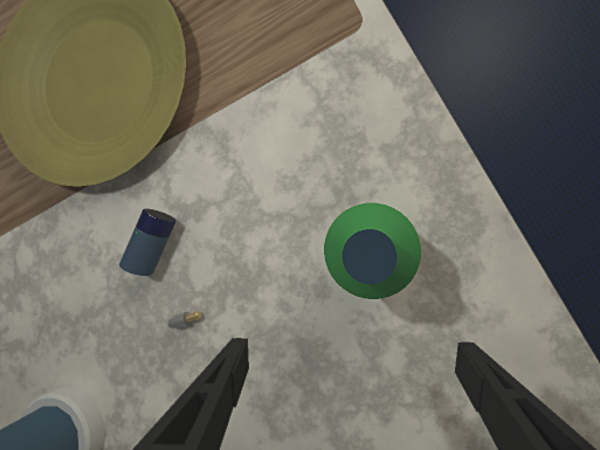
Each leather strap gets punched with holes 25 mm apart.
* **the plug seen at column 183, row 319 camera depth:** 336 mm
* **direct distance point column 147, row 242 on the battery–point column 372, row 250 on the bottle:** 243 mm
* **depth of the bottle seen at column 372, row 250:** 173 mm
